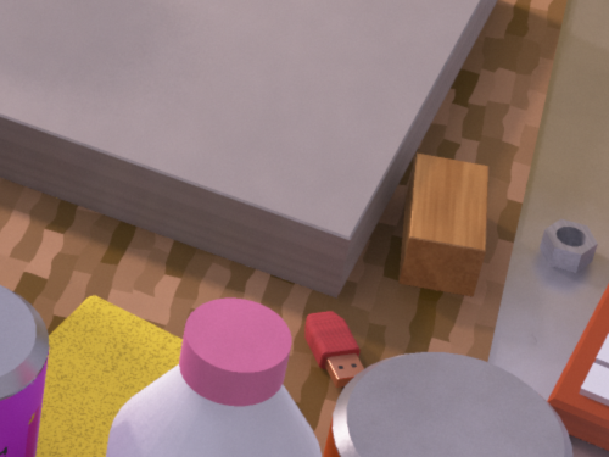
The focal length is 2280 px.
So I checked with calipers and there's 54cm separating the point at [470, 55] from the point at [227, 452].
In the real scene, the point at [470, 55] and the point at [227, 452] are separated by 54cm, point to point.
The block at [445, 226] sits 114cm from the camera.
